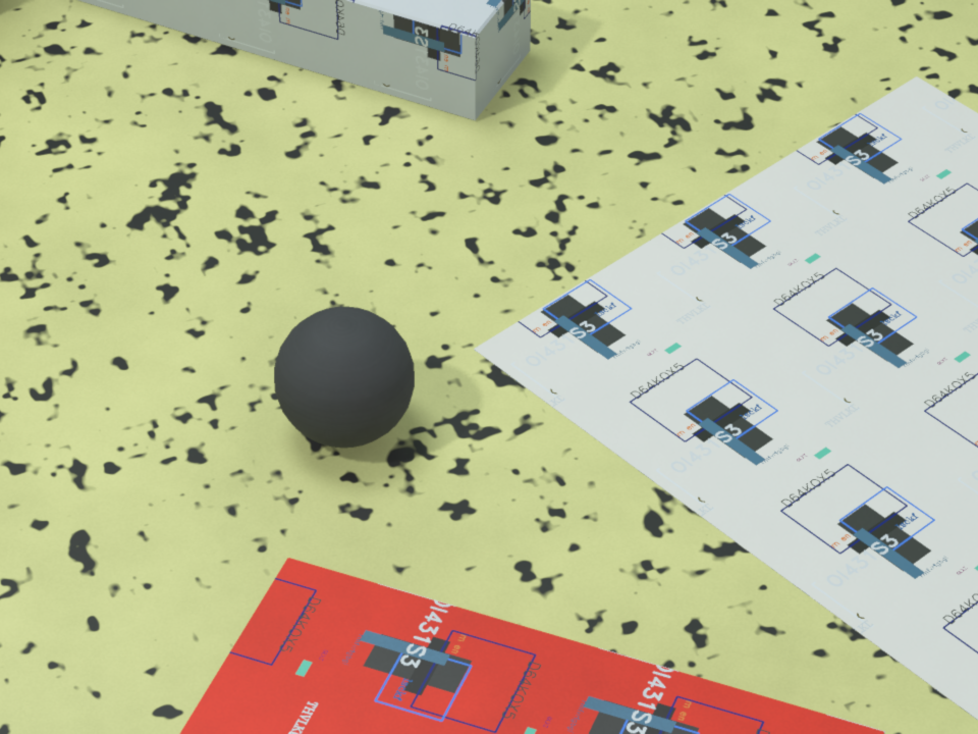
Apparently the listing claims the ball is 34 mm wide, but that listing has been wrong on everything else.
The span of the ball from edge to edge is 42 mm.
